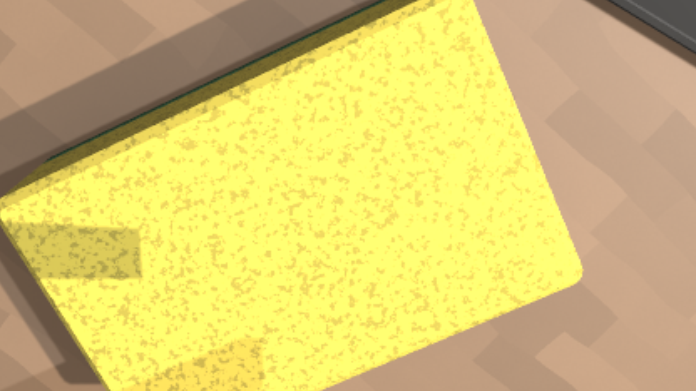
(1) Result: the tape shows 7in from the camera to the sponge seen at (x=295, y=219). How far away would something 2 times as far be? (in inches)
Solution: 14in
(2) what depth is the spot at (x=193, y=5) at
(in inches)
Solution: 8in
